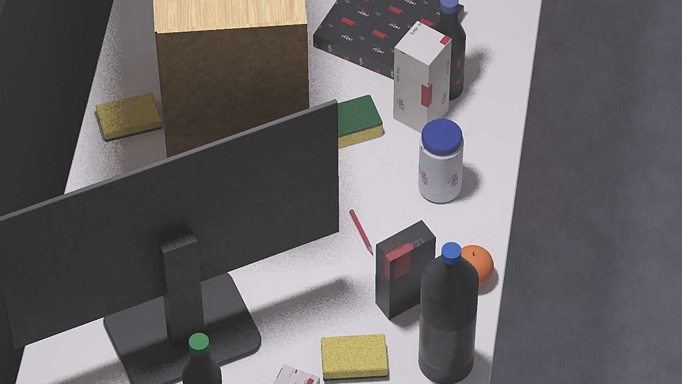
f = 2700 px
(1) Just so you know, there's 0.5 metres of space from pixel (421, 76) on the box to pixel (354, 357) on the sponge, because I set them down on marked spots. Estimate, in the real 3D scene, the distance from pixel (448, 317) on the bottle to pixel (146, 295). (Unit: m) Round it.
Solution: roughly 0.5 metres
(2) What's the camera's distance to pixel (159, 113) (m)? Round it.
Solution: roughly 4.7 metres
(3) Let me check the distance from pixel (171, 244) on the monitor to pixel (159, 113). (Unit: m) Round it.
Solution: roughly 0.6 metres
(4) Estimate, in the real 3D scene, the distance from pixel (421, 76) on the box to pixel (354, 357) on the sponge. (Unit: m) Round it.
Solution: 0.5 metres
